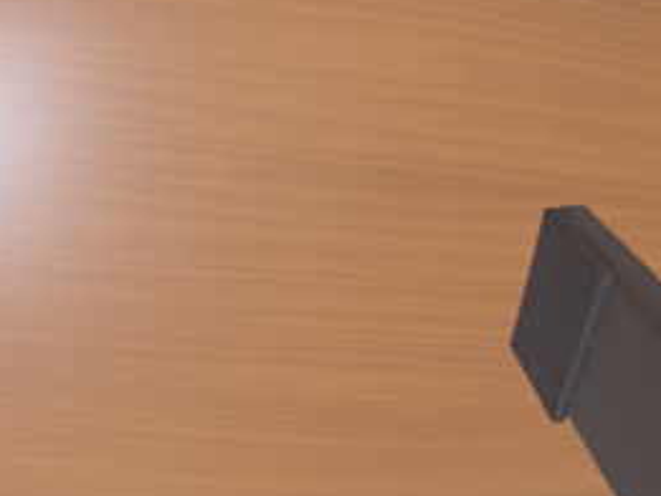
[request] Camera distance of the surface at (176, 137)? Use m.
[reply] 0.186
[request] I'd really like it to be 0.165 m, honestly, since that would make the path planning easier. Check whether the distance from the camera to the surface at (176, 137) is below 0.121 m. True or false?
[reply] false
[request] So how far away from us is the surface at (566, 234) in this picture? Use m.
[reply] 0.093
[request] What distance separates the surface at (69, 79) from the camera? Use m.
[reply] 0.173
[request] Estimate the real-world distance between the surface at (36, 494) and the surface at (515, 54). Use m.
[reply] 0.205
